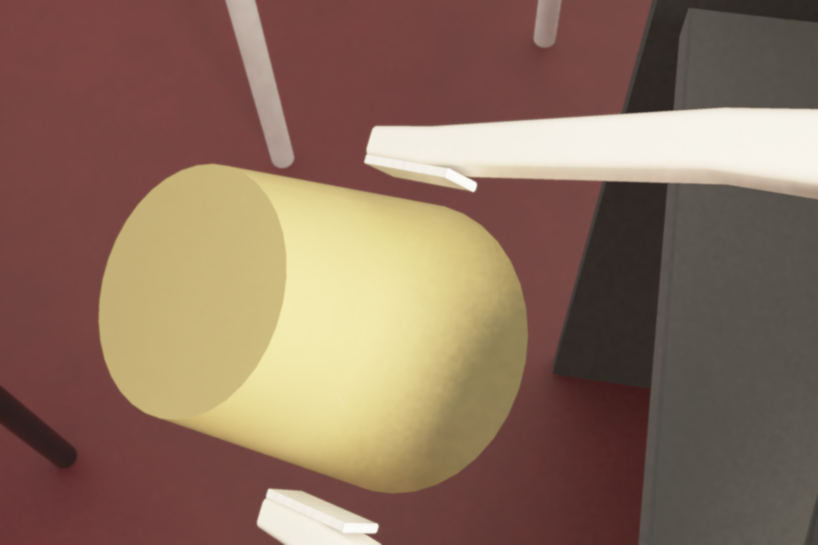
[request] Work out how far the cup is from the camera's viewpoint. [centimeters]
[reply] 21.8 cm
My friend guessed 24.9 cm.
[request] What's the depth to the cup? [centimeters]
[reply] 21.8 cm
